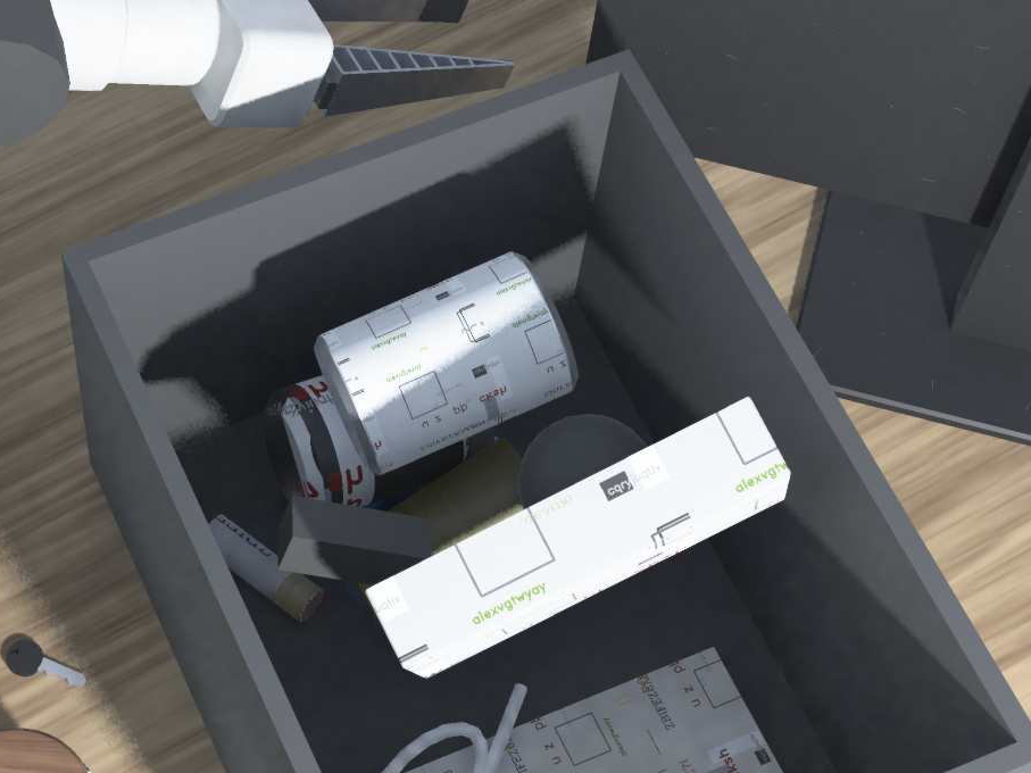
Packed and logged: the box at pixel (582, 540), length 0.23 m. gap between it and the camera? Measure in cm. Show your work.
True size = 23.0 cm (your figure)
Endpoints: (387, 637), (775, 443)
Apparent size = √((775 - 387)² + (637 - 443)²) = 434 px
Focal length ≈ 2570 px
Distance = focal length · true size / apparent size = 2570 · 23.0 / 434 = 136.2 cm
